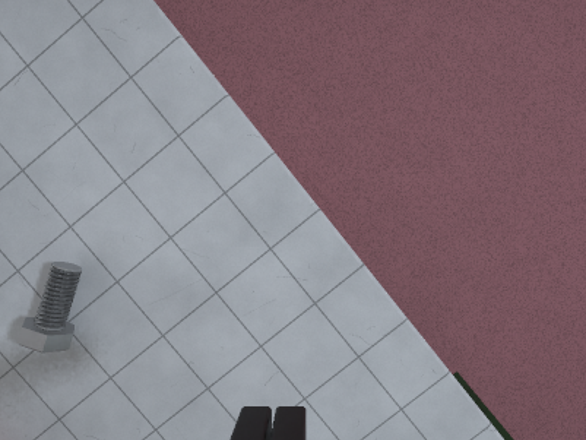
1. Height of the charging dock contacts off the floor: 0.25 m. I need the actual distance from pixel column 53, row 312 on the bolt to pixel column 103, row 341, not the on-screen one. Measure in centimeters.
3.3 centimeters
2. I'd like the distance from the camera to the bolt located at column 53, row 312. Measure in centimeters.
24.8 centimeters
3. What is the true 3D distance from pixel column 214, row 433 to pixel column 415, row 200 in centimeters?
77.6 centimeters
